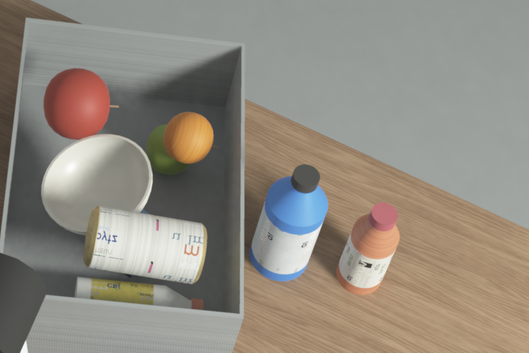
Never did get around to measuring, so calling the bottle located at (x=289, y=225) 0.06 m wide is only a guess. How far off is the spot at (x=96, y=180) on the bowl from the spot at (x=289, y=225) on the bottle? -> approx. 0.23 m
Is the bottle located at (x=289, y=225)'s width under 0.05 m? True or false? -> false
